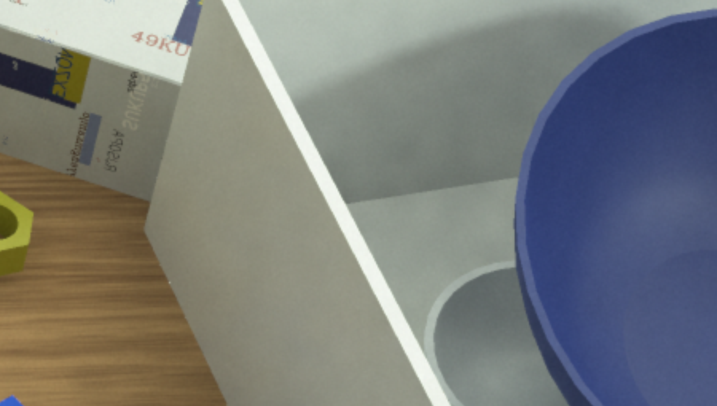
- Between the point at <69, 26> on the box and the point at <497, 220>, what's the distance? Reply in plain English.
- My estimate is 0.17 meters.
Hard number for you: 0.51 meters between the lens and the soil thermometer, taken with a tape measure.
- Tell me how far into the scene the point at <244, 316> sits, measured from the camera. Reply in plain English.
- Depth: 1.23 meters.
